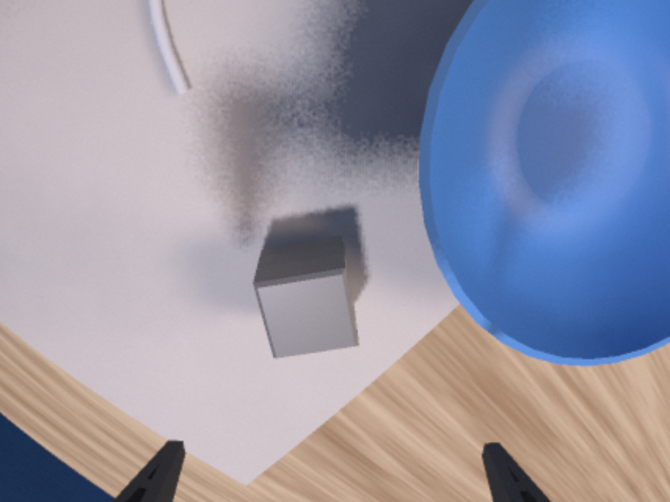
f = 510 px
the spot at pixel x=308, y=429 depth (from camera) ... 22.4 cm.
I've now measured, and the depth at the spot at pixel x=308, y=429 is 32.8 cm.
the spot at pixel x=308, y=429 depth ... 32.8 cm.
